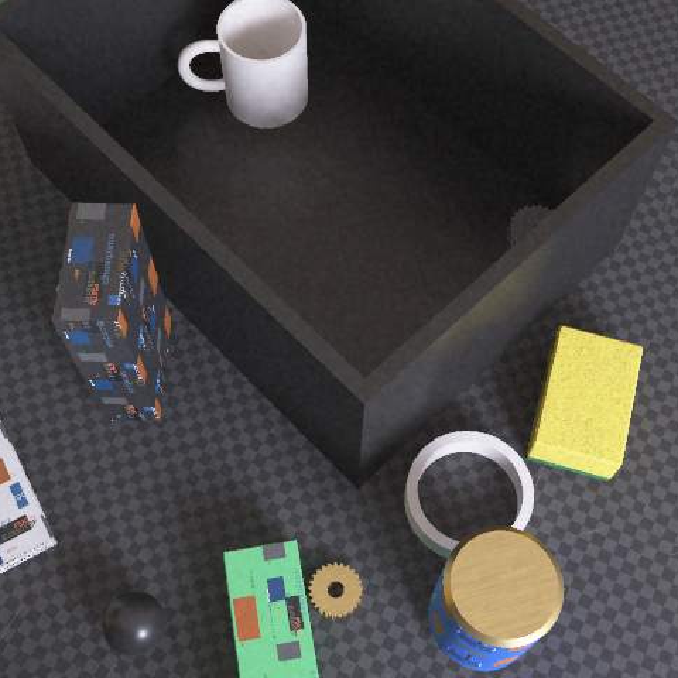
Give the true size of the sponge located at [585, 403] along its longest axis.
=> 10.6 centimetres
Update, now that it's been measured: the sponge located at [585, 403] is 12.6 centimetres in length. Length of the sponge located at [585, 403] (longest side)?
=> 12.6 centimetres
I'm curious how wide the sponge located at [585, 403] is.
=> 7.9 centimetres
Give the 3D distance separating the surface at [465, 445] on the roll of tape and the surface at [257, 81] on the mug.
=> 40.5 centimetres
